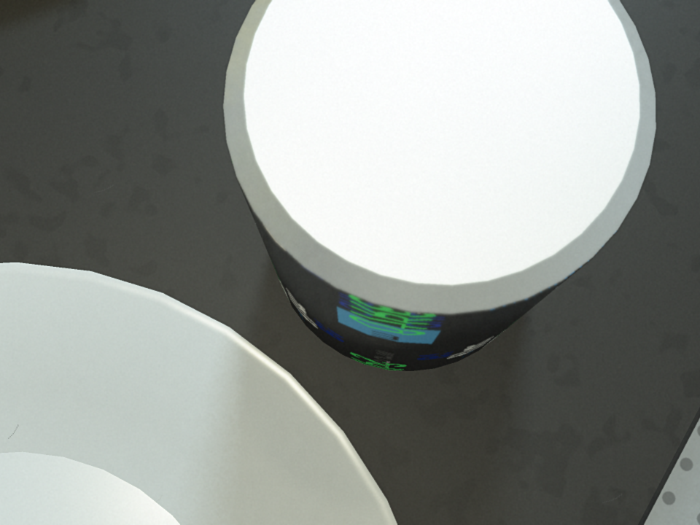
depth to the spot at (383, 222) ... 146 mm
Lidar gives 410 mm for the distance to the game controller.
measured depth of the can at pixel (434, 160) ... 148 mm
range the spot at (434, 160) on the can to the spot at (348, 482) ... 104 mm
